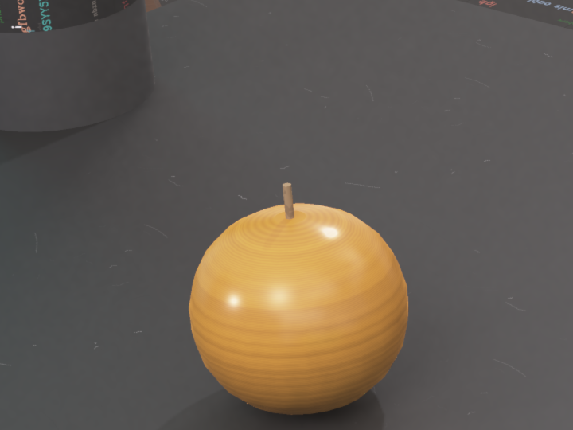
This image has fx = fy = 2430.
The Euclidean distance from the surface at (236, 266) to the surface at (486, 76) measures 276 mm.
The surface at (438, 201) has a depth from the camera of 833 mm.
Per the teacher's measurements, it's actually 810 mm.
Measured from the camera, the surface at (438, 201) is 810 mm away.
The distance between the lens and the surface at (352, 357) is 660 mm.
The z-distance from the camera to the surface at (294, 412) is 673 mm.
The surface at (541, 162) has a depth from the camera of 832 mm.
